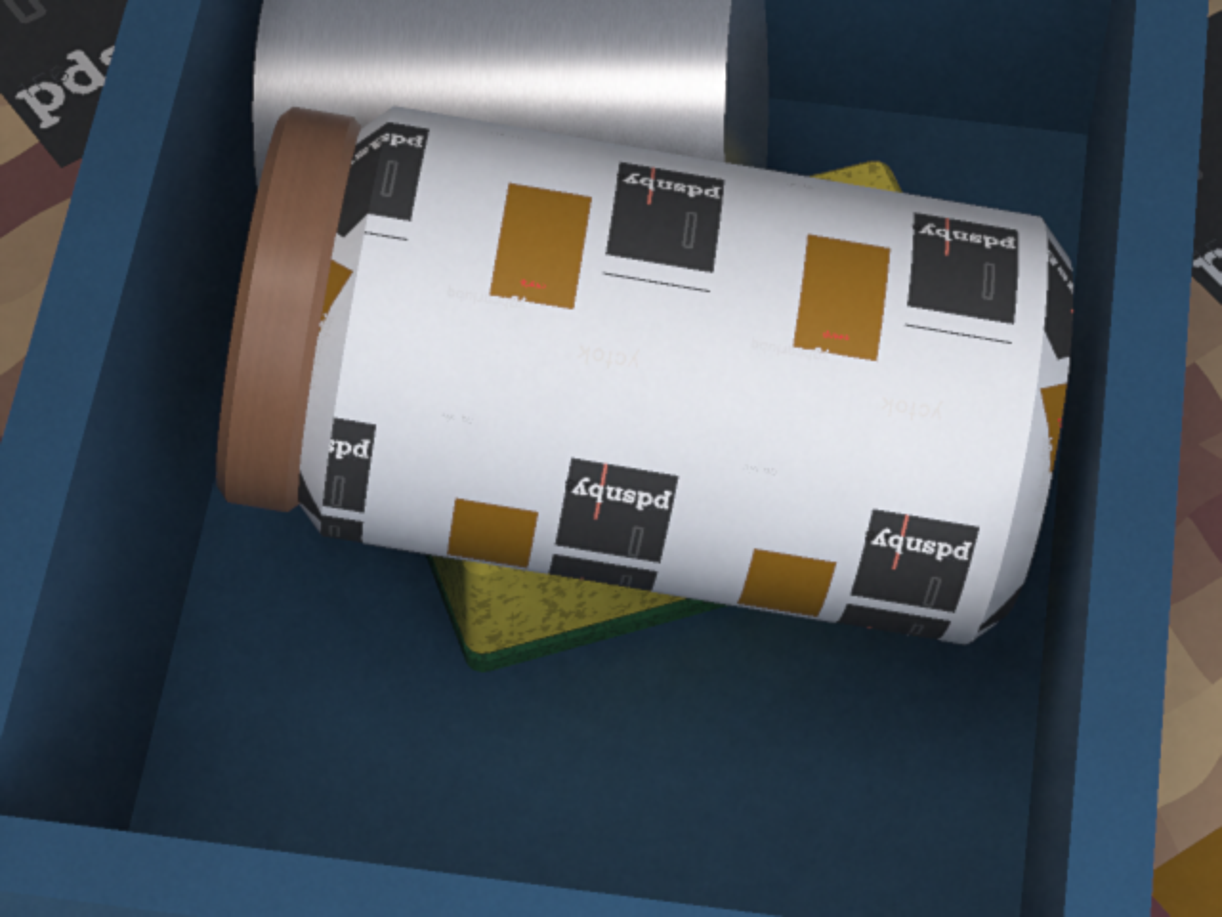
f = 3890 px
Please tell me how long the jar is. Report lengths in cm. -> 14.5 cm
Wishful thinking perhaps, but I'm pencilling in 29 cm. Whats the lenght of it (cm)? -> 14.5 cm
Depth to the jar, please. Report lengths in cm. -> 67.4 cm
